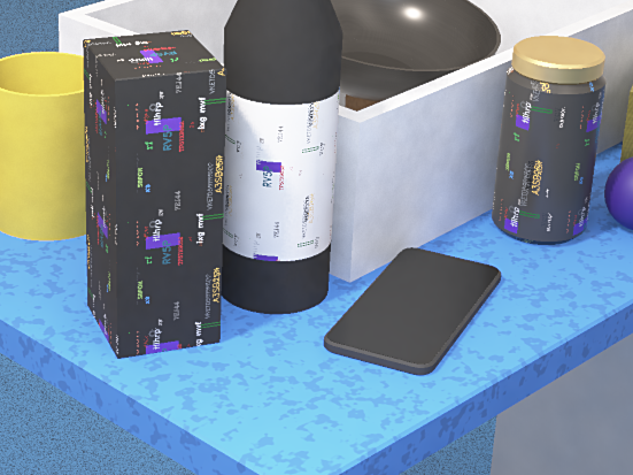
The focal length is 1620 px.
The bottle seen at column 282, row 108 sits 1014 mm from the camera.
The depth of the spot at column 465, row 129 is 1177 mm.
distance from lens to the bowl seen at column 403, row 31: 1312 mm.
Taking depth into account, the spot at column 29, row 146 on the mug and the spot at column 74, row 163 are 32 mm apart.
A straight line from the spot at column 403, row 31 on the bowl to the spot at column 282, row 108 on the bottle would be 379 mm long.
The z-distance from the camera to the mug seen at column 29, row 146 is 1063 mm.
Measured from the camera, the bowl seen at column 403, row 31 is 1312 mm away.
